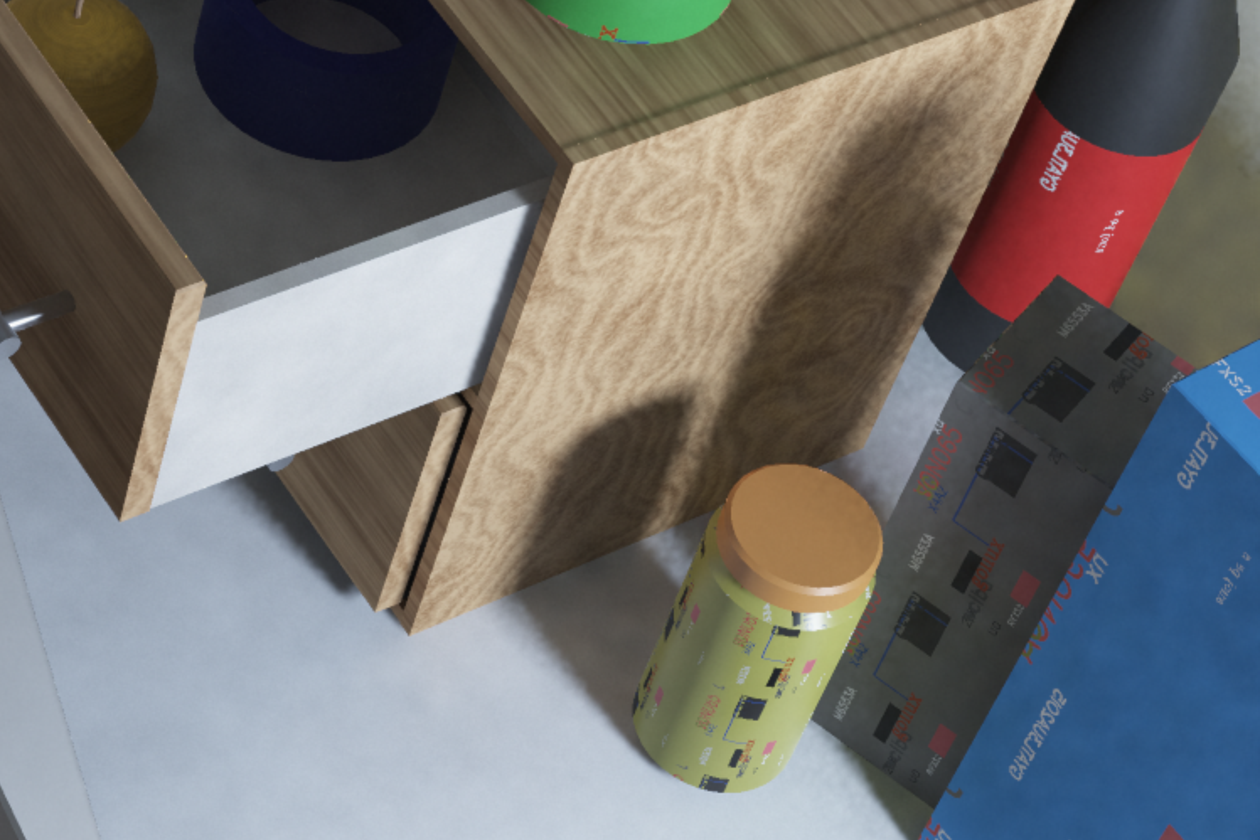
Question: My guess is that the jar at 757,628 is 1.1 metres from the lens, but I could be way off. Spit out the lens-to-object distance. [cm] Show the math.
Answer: True span ~ 6.4 cm
Endpoints: (679, 590), (835, 666)
Span in pixels = sqrt((835 - 679)**2 + (666 - 590)**2) = 174 px
Focal length ~ 3910 px
Depth = focal length * true span / span in pixels = 3910 * 6.4 / 174 = 143.8 cm
